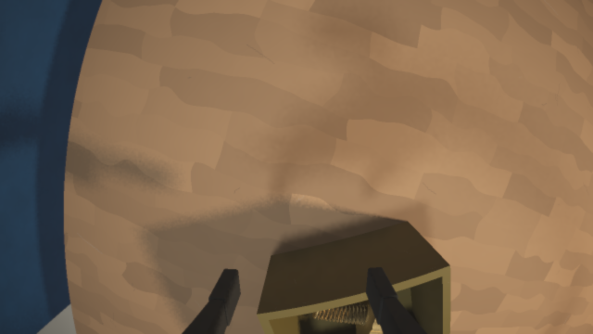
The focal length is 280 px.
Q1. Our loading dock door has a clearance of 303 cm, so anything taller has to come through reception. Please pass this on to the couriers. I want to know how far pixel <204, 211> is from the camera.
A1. The distance from the camera to pixel <204, 211> is 22.9 cm.

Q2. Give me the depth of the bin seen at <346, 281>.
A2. The range from the camera to the bin seen at <346, 281> is 16.6 cm.

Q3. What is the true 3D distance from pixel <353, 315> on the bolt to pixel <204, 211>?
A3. The straight-line distance between pixel <353, 315> on the bolt and pixel <204, 211> is 15 cm.

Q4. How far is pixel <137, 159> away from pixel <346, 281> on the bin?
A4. In the real scene, pixel <346, 281> on the bin and pixel <137, 159> are separated by 19.6 cm, point to point.

